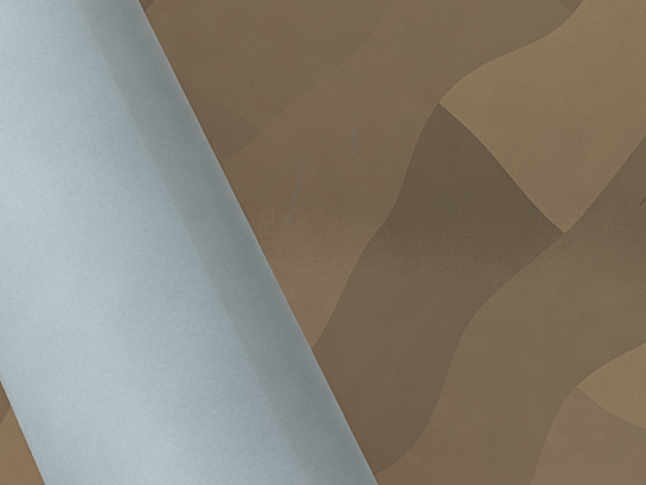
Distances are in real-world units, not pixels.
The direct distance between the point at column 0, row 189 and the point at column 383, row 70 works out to 0.286 meters.
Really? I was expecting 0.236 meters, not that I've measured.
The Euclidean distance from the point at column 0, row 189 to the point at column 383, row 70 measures 0.286 meters.
